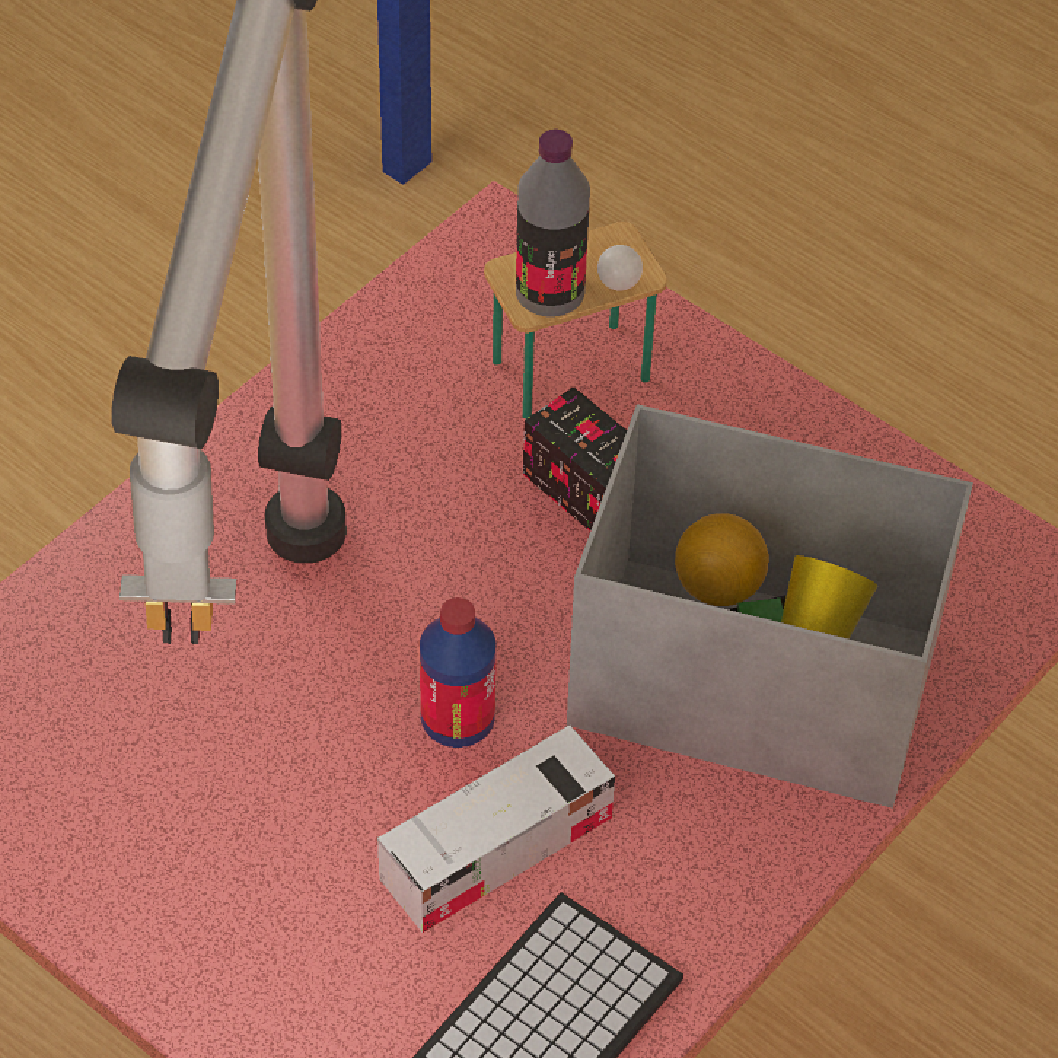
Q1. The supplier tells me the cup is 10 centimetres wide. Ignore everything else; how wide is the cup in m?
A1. 0.1 meters.

